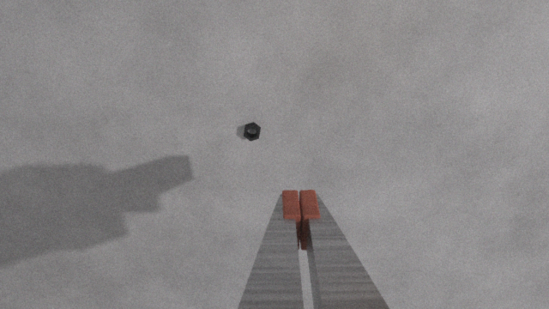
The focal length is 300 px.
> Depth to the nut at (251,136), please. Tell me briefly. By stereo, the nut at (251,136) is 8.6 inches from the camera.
The distance from the camera to the nut at (251,136) is 8.6 inches.
